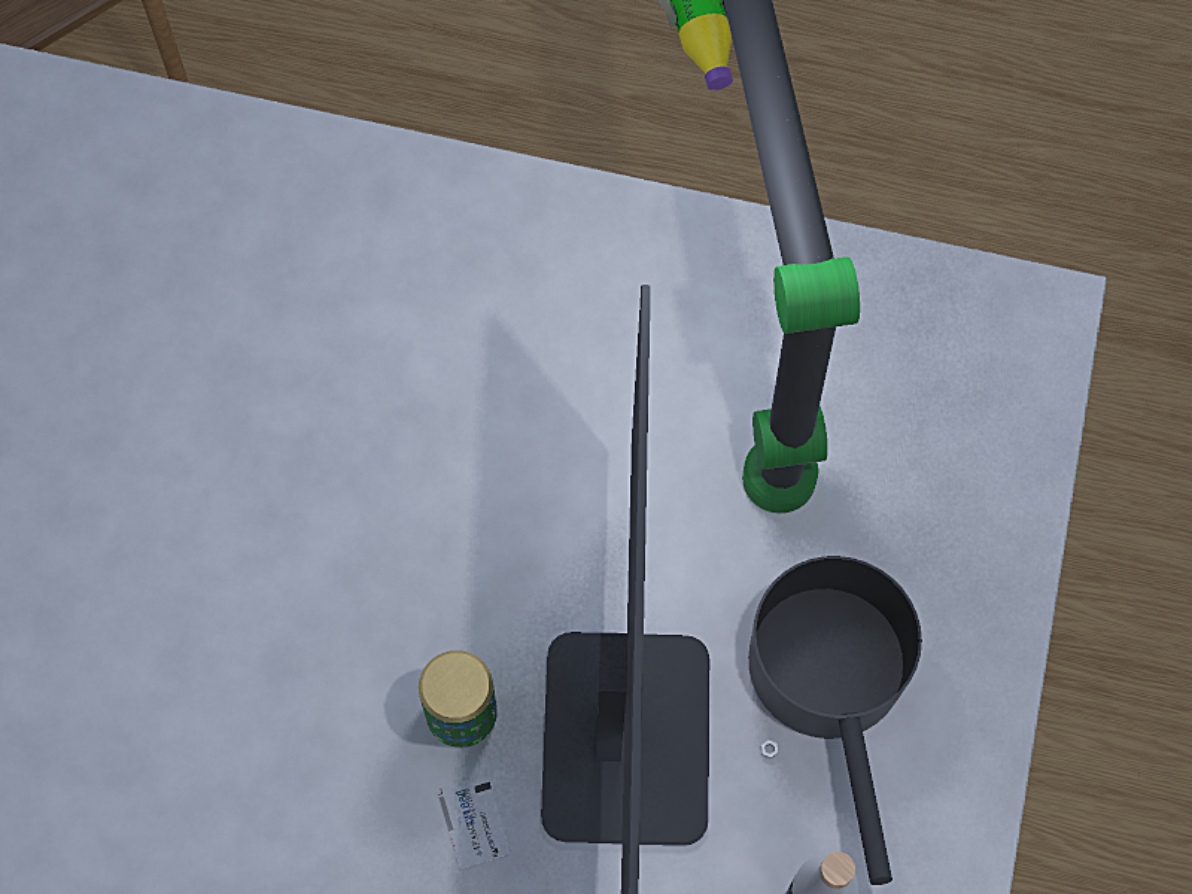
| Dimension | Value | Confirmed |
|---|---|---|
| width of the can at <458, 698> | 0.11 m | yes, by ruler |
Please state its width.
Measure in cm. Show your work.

Actual span = 11.0 cm, as given
So the width is 11.0 cm.
